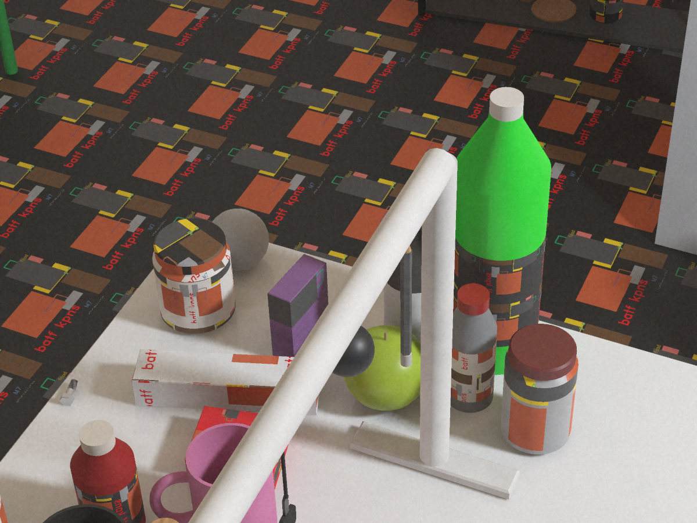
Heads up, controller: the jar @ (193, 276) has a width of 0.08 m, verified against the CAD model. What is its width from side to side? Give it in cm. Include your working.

Actual span ≈ 8.0 cm, as given
Answer: 8.0 cm
